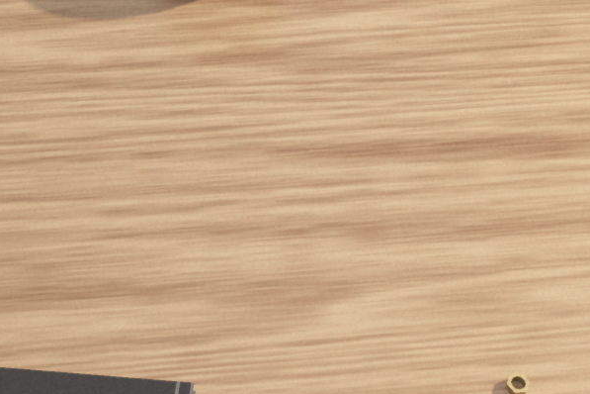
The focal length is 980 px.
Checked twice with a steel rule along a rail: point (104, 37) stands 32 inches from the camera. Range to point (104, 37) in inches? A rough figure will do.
It's 32 inches.

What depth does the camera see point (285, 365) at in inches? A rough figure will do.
25 inches from the camera.

